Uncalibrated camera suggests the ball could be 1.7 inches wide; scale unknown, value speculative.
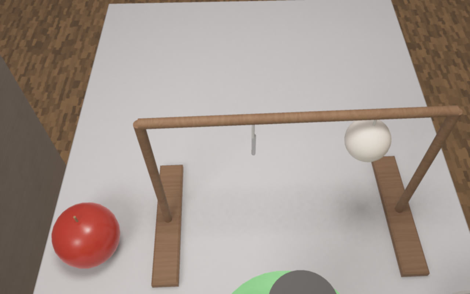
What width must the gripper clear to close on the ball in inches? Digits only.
1.6
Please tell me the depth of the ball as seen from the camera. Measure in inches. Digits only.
15.8
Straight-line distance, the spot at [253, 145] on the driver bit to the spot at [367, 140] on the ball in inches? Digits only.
4.1
